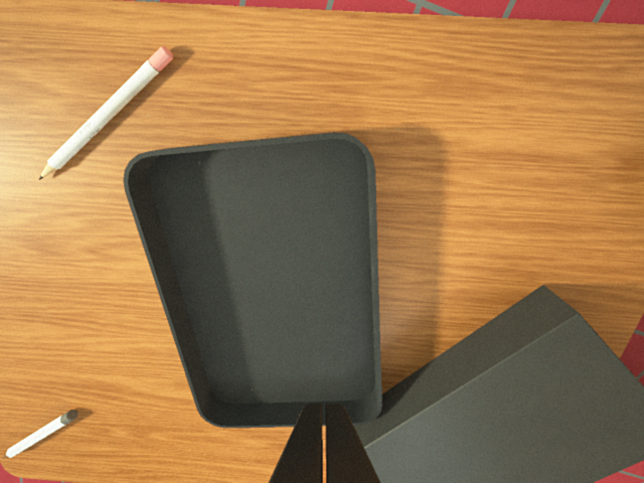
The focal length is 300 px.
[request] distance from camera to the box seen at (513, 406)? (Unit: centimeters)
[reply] 21.5 centimeters
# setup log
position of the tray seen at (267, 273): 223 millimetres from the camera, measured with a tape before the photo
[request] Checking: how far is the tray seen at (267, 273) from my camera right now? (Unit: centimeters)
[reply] 22.3 centimeters
